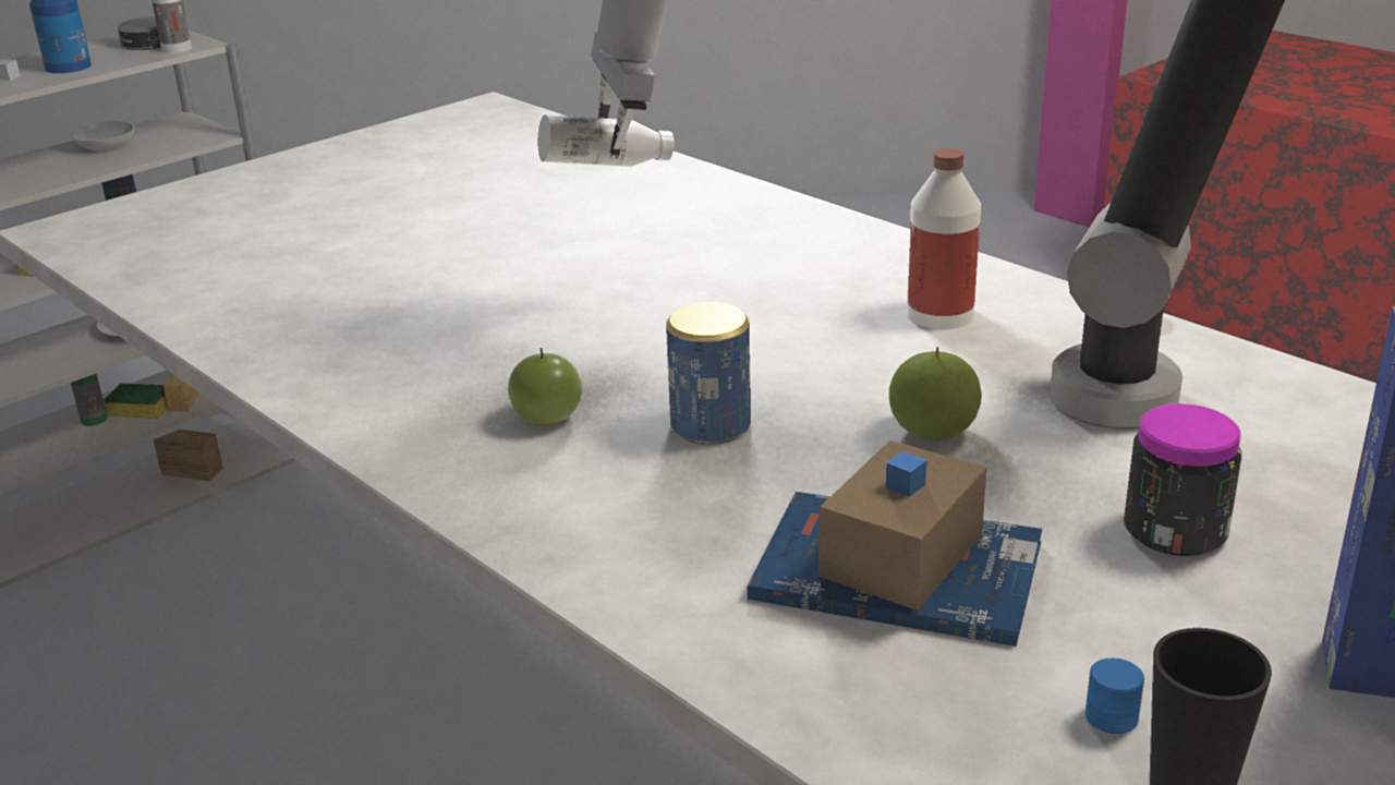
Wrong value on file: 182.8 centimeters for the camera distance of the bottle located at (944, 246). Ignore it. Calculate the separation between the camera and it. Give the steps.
Physical size ≈ 6.7 cm
Endpoints: (910, 237), (978, 240)
Size in pixels = √((978 - 910)² + (240 - 237)²) = 68 px
Focal length ≈ 1490 px
Depth = focal length · physical size / size in pixels = 1490 · 6.7 / 68 = 146.8 cm
